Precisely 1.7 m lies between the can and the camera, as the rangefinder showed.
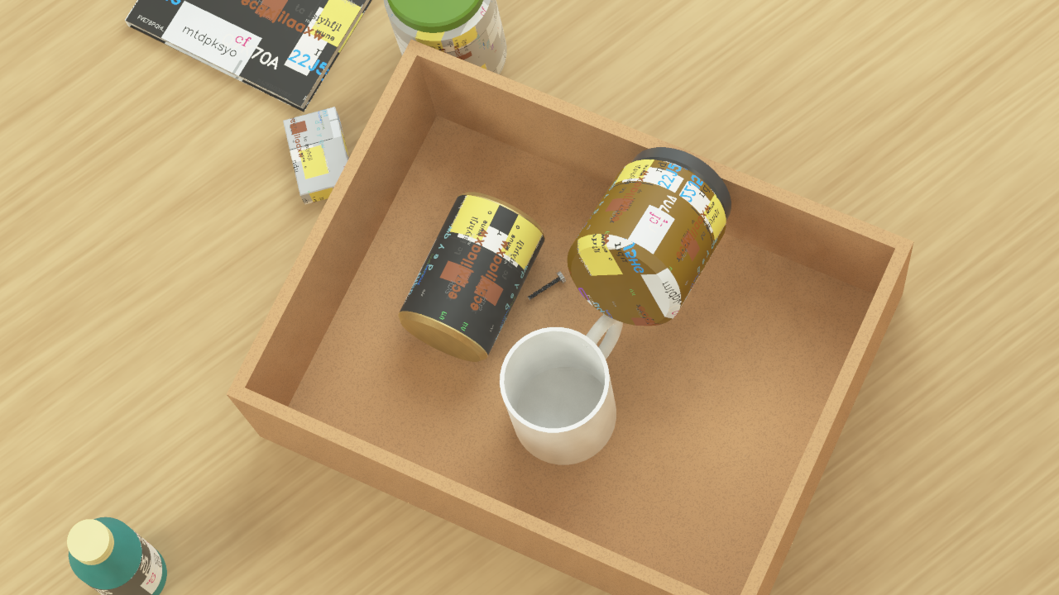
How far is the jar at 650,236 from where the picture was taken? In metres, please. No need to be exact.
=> 1.6
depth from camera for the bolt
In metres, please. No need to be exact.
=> 1.8
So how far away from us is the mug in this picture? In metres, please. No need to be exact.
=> 1.7
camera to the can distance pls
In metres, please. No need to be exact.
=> 1.7
